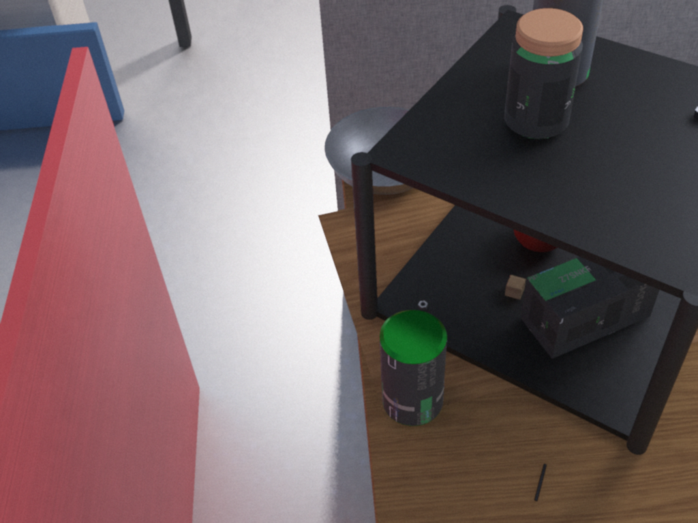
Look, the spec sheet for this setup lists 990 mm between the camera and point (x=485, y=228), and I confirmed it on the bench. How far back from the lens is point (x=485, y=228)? 990 mm
